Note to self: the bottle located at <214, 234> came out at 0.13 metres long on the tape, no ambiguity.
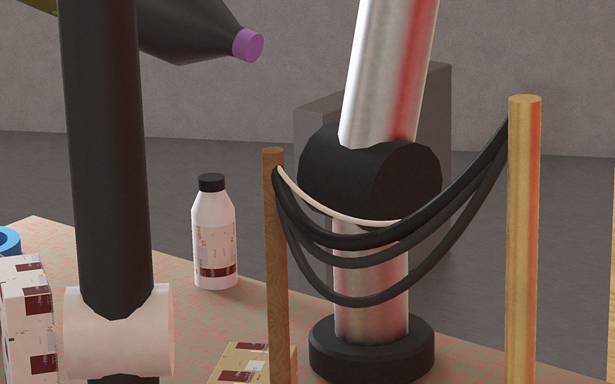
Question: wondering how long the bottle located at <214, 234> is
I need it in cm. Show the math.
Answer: Physical size ≈ 13.0 cm (from the question)
No estimate is needed, so the answer is 13.0 cm.
